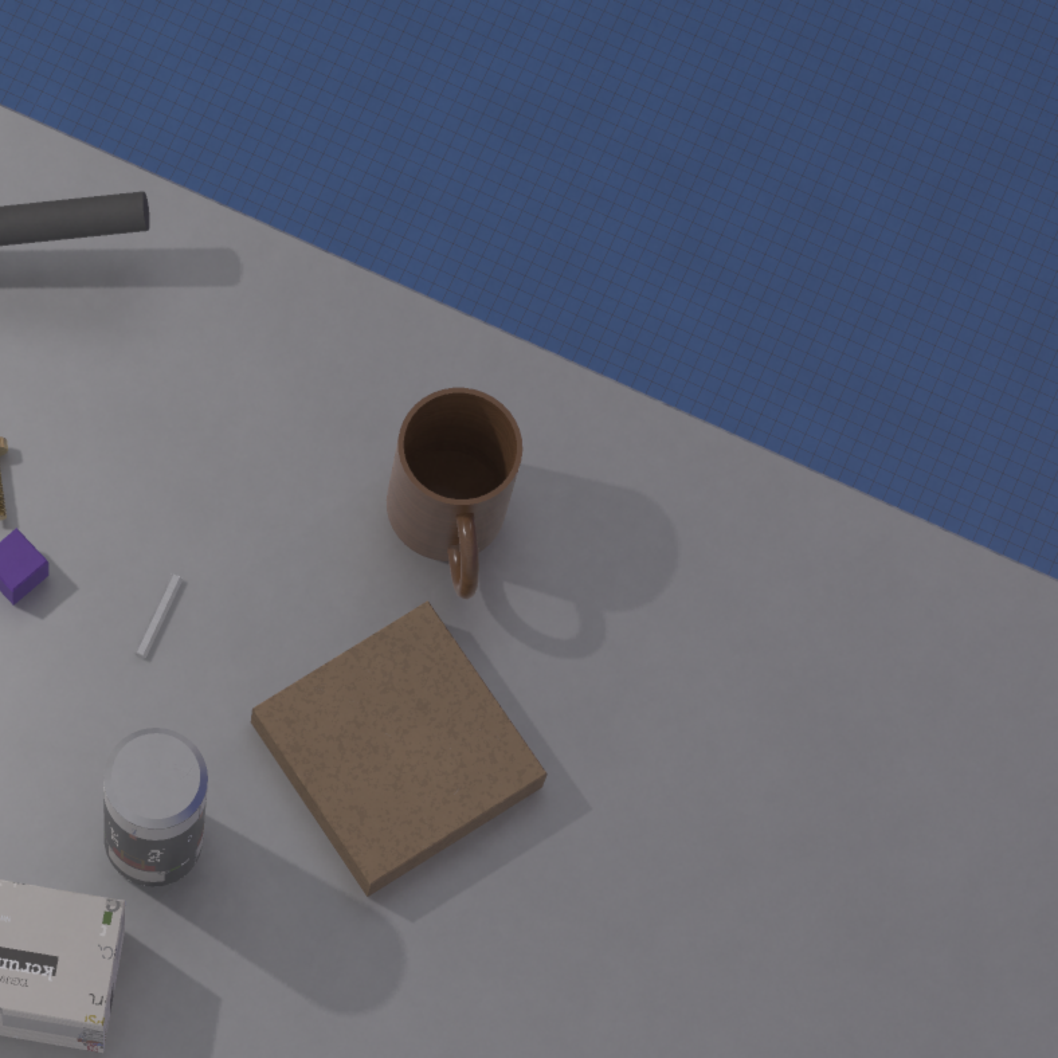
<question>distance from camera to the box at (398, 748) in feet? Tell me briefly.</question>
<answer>The depth is 7.1ft.</answer>
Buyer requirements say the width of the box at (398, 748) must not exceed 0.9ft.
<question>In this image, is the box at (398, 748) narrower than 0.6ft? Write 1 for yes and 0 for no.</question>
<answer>1</answer>
